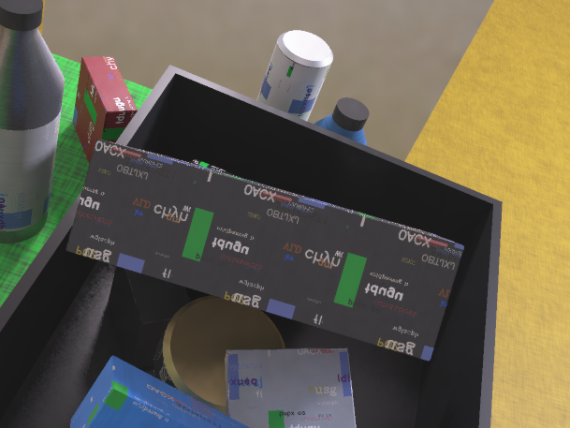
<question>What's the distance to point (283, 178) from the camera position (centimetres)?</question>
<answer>67.9 centimeters</answer>
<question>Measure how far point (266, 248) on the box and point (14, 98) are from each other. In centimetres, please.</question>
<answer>21.9 centimeters</answer>
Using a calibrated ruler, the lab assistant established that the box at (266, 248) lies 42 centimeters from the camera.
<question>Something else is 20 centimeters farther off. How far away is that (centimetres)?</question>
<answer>62 centimeters</answer>
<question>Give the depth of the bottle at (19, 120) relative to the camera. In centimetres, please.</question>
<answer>52.9 centimeters</answer>
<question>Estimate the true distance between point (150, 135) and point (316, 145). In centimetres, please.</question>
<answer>13.8 centimeters</answer>
